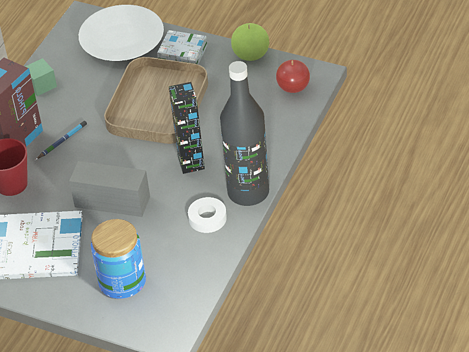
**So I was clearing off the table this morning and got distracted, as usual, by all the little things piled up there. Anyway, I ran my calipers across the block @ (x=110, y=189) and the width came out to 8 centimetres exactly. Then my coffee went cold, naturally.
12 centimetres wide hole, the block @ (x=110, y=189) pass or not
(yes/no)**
Yes.

